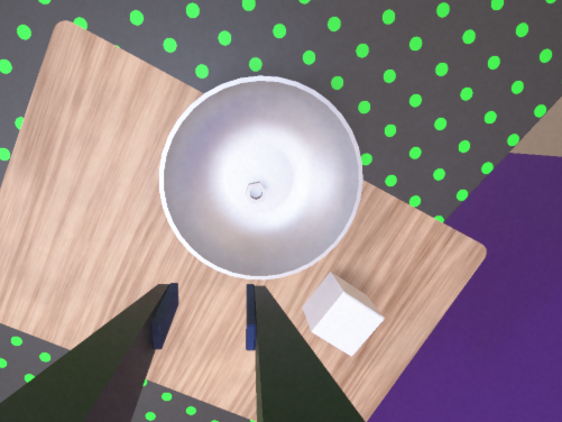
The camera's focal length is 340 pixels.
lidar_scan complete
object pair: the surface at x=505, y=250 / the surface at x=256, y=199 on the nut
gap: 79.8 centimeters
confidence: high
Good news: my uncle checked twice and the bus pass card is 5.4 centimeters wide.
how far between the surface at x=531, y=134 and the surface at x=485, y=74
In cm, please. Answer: 116
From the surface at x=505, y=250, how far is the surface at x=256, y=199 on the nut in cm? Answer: 79.8
